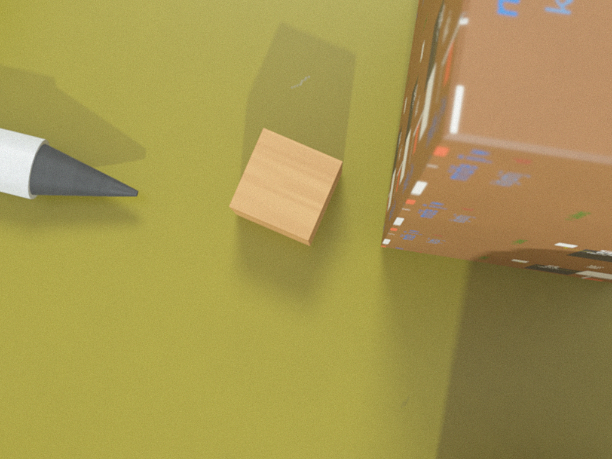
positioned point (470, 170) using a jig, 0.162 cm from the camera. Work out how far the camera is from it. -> Roughly 0.162 m. The 0.162 cm figure must have the wrong number or unit.
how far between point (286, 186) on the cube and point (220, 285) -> Approx. 0.041 m
